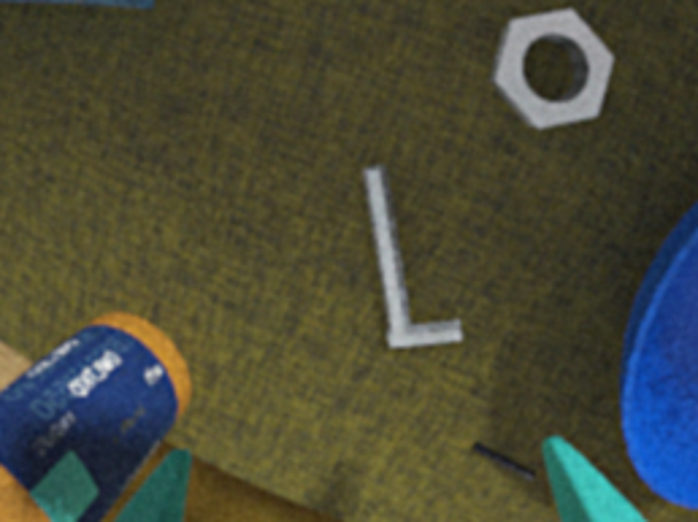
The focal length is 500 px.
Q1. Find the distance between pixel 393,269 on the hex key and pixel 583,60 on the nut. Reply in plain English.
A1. About 10.8 cm apart.

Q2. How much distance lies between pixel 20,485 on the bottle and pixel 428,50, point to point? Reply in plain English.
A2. Roughly 21.5 cm.

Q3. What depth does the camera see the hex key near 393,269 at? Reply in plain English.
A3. Approximately 20 cm.

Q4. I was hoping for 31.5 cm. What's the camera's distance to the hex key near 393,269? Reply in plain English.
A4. Around 20 cm.

